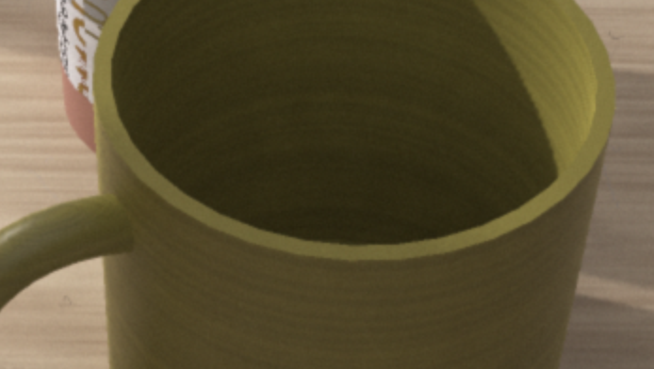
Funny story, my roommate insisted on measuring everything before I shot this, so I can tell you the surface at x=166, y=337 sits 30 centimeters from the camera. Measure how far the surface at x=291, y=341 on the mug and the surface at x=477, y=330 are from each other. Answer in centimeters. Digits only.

2.9

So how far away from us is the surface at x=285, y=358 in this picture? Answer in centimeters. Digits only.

28.8

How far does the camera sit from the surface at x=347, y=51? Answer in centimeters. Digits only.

34.8

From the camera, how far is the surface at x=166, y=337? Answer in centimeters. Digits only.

30

